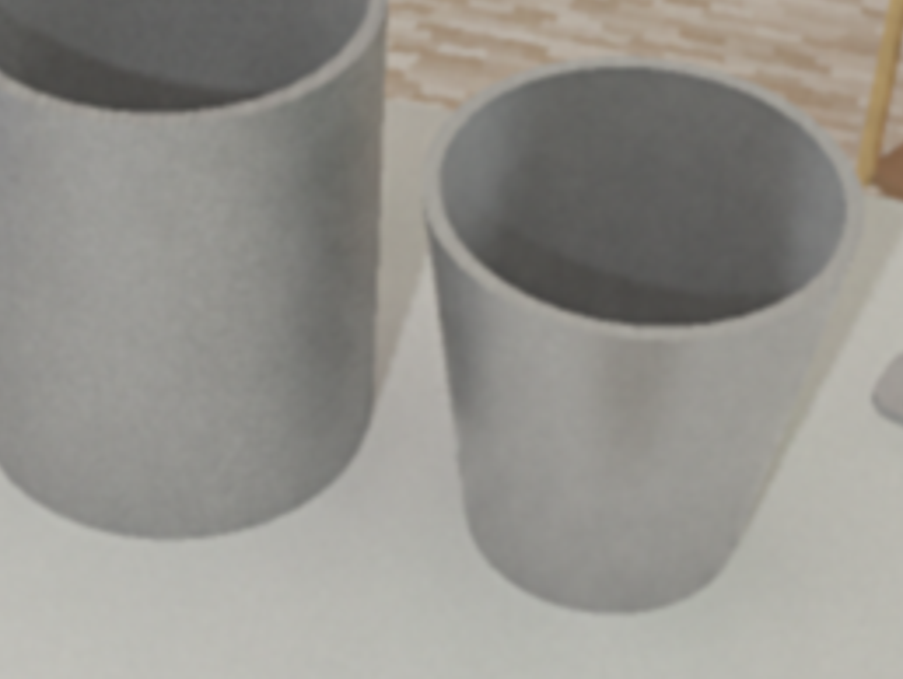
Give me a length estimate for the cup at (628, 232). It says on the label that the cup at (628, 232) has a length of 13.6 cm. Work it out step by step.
Physical span ≈ 13.6 cm (your figure)
Answer: 13.6 cm
